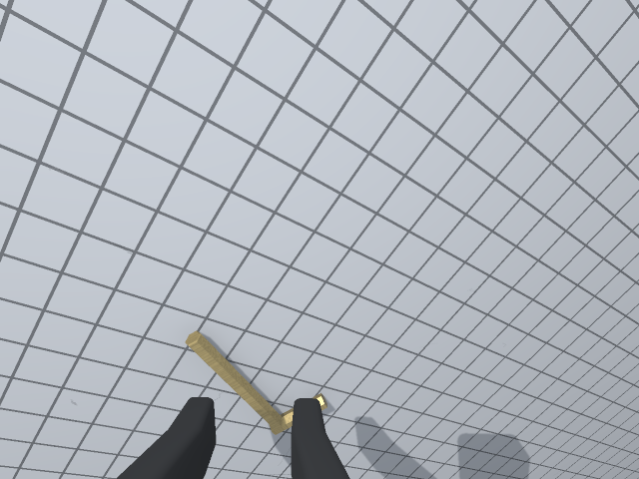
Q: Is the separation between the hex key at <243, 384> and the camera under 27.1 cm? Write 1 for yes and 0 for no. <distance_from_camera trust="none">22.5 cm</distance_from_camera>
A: 1
